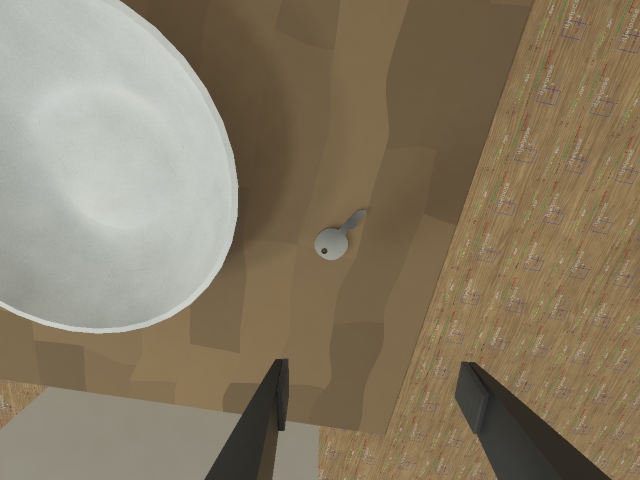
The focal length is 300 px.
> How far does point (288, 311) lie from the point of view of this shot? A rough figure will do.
0.2 metres
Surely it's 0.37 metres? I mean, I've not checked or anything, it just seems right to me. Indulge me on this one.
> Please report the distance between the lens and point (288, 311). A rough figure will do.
0.2 metres
